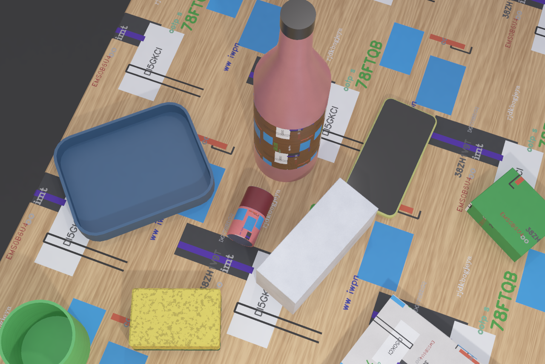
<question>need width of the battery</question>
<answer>~3.2 cm</answer>
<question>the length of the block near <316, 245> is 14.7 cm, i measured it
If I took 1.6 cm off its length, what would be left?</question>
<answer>13.1 cm</answer>
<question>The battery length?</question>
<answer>~6.6 cm</answer>
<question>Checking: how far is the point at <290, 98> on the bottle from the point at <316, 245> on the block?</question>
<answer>~17.9 cm</answer>
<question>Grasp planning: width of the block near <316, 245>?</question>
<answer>~6.1 cm</answer>
